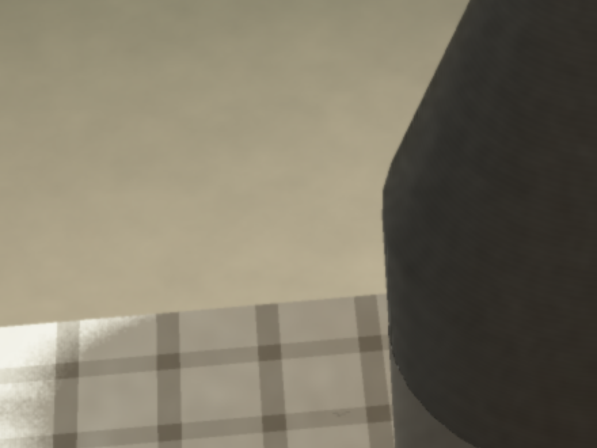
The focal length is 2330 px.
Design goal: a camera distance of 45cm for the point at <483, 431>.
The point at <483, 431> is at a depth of 24.8cm.
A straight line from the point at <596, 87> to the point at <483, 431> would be 4.3cm long.
